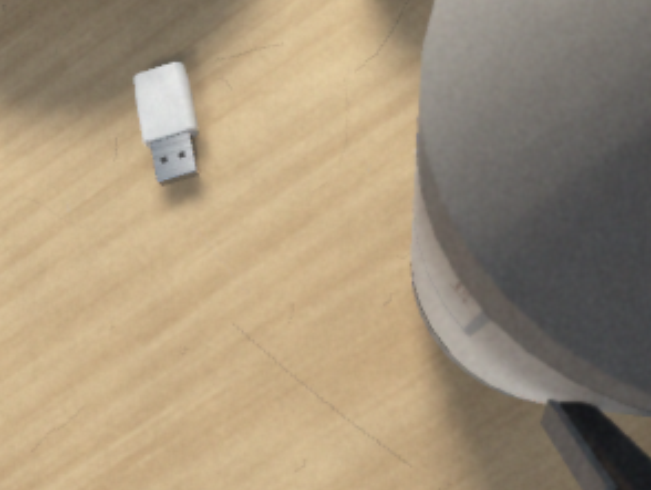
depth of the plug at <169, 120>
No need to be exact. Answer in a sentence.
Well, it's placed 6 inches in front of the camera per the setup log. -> The depth is 6 inches.
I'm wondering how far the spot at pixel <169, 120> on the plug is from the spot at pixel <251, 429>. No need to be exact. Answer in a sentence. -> I get 3 inches.
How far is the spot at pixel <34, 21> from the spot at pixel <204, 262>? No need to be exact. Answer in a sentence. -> I get 3 inches.
